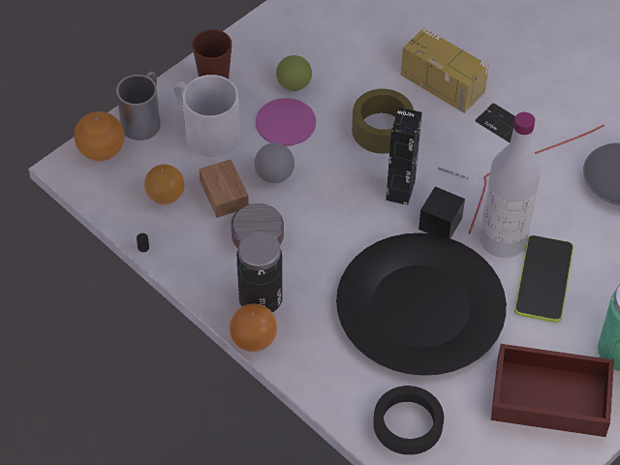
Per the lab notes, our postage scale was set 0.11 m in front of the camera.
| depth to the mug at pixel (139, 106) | 2.64 m |
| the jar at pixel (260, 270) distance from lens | 2.41 m |
